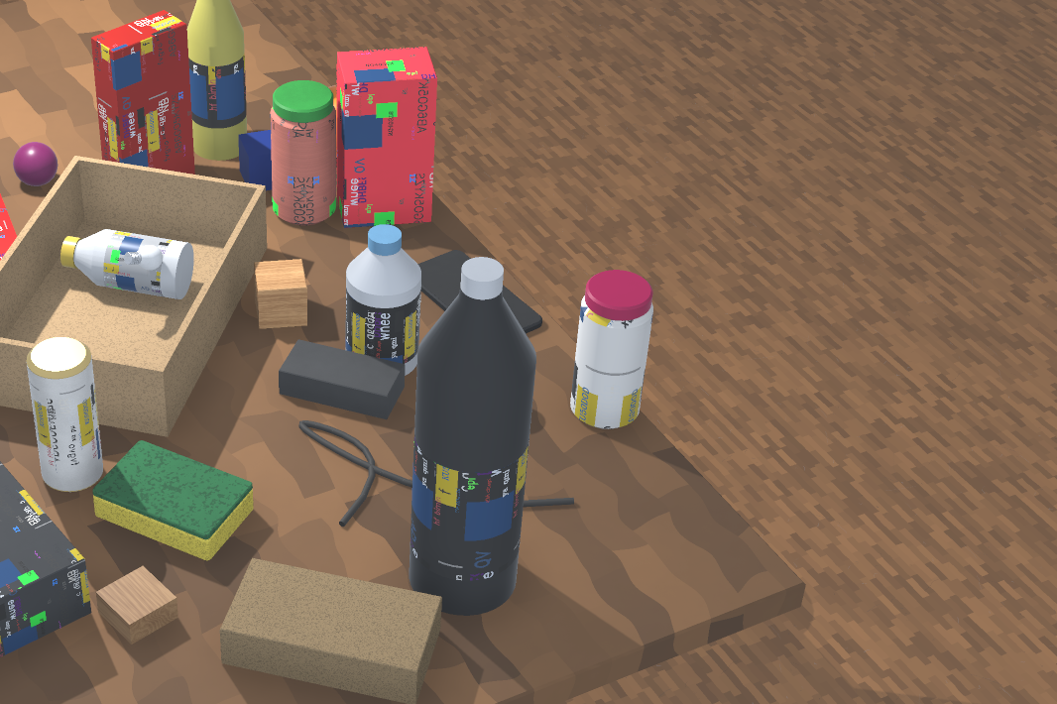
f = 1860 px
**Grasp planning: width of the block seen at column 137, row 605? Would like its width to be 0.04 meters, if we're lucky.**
In reality, the block seen at column 137, row 605 is 0.05 meters wide.

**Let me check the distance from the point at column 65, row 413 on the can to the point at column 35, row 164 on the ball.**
In the real scene, the point at column 65, row 413 on the can and the point at column 35, row 164 on the ball are separated by 0.47 meters, point to point.

